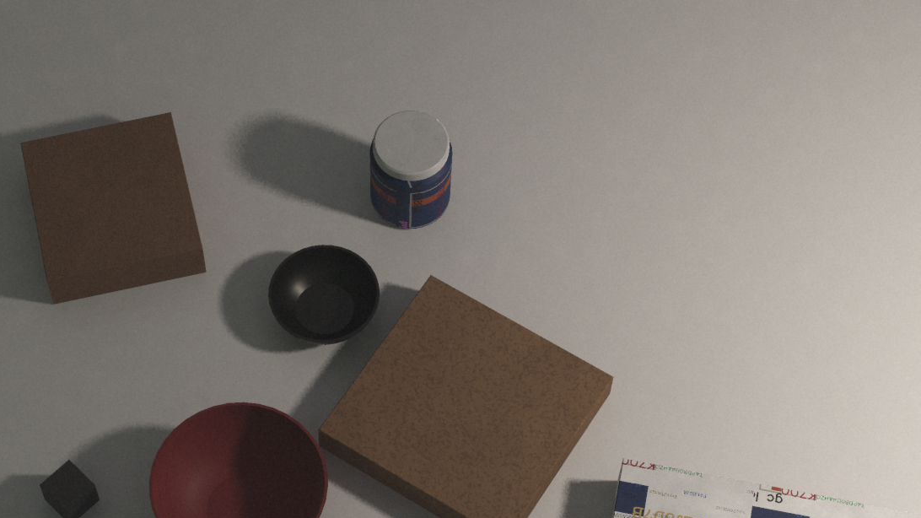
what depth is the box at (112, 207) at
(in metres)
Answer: 2.16 m
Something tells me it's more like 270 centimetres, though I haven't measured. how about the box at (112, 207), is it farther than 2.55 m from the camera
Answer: No
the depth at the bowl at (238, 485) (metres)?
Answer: 2.06 m
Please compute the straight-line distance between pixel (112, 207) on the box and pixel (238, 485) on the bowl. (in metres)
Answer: 0.32 m
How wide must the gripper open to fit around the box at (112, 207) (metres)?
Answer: 0.16 m
